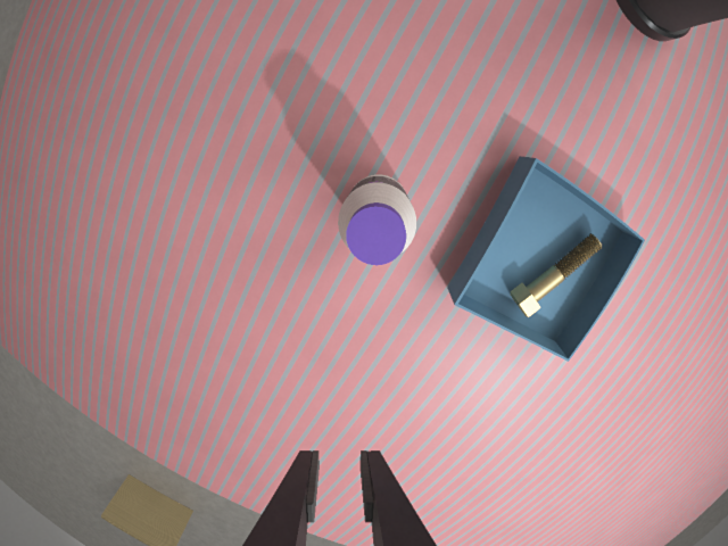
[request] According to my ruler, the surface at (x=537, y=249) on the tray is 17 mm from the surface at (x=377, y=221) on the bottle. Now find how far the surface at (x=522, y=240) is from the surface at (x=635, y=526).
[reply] Roughly 61 centimetres
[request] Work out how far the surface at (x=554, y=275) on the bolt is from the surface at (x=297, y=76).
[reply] Roughly 25 centimetres
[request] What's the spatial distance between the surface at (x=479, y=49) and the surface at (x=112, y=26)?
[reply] Roughly 32 centimetres
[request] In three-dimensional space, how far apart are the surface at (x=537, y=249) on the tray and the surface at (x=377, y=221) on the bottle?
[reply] It looks closer to 17 centimetres, so I'd double-check that 17 mm.
